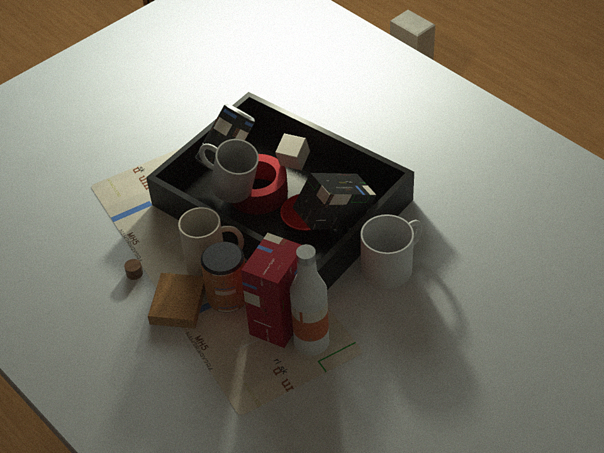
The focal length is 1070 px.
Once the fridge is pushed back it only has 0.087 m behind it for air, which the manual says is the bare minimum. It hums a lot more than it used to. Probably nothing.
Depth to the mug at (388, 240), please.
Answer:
~1.92 m
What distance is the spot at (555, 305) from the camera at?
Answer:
~1.84 m
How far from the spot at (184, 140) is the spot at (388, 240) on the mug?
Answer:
~0.51 m
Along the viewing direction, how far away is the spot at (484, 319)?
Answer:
~1.83 m
